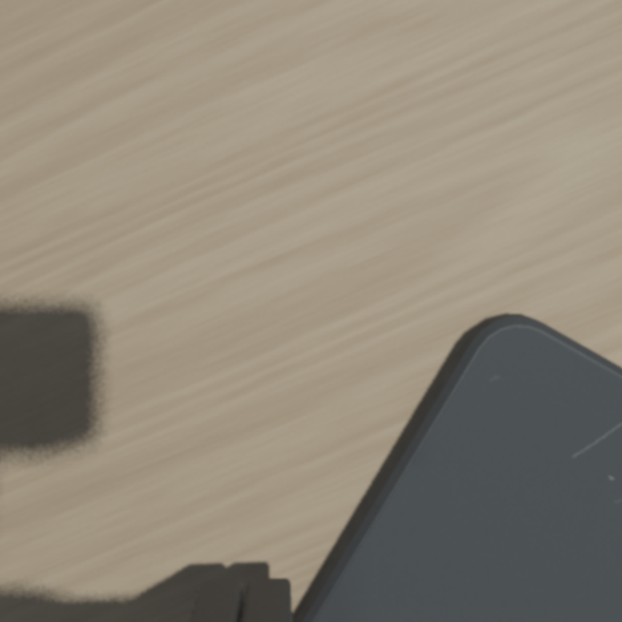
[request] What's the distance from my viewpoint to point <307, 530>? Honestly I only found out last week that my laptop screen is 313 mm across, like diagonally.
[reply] Somewhere near 162 mm.
